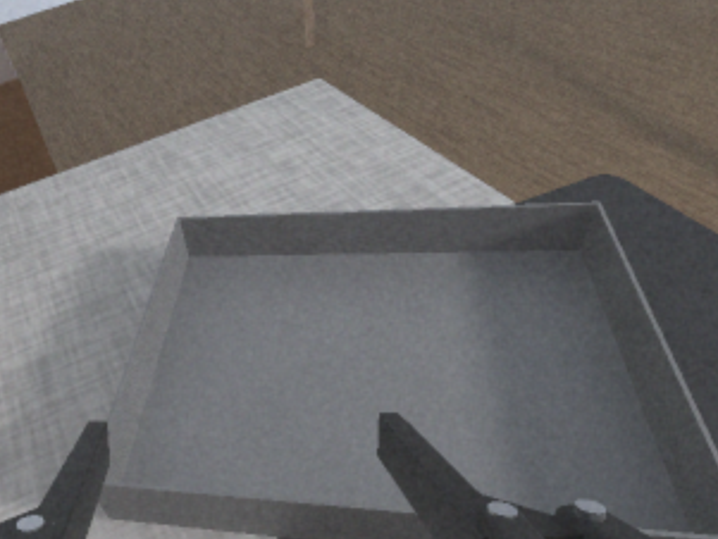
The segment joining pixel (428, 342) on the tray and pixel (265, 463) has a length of 5 in.
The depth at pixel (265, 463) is 12 in.
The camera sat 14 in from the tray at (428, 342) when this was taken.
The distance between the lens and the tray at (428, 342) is 14 in.
